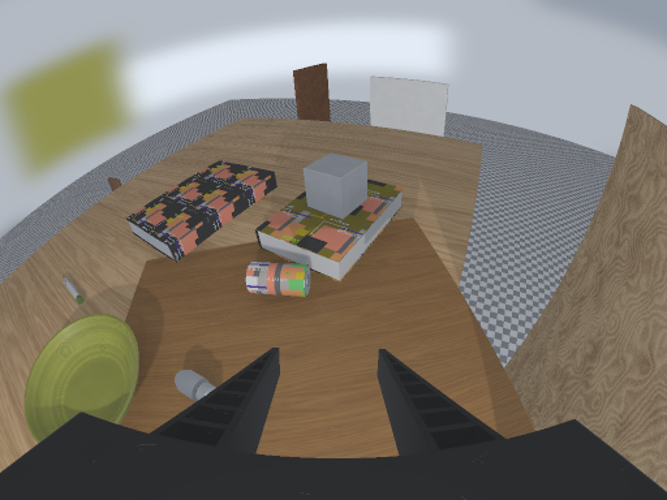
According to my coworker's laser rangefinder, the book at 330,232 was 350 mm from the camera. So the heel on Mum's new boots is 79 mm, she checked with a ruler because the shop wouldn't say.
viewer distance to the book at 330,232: 350 mm
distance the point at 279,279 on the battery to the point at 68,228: 540 mm
